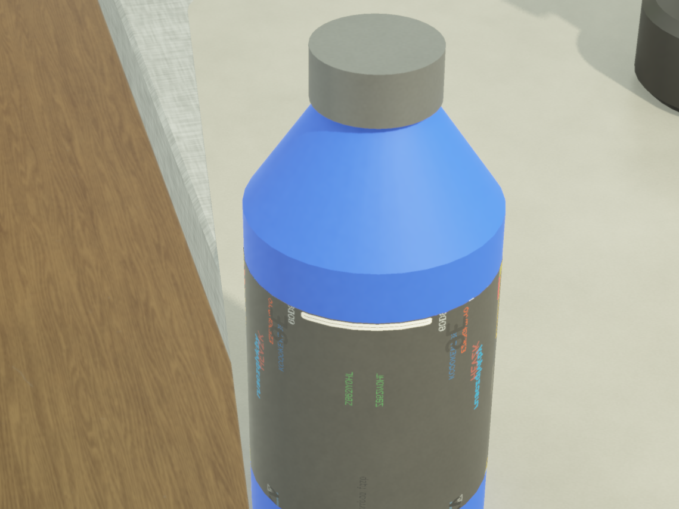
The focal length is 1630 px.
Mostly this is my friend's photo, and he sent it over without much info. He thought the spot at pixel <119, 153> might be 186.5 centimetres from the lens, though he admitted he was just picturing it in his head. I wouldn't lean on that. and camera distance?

241.8 centimetres

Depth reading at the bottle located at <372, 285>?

35.3 centimetres

